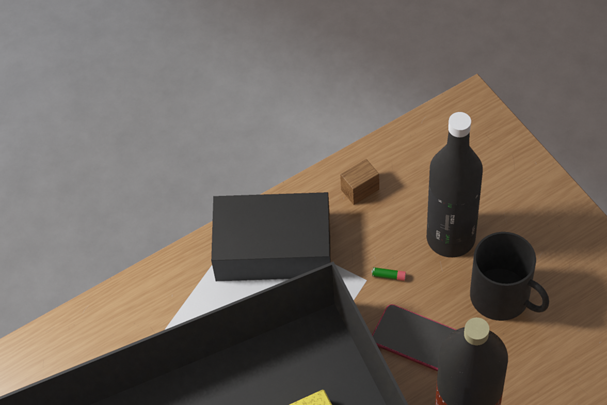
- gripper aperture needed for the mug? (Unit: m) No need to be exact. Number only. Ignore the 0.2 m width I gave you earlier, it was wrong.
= 0.1
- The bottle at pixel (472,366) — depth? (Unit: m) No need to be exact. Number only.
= 1.7
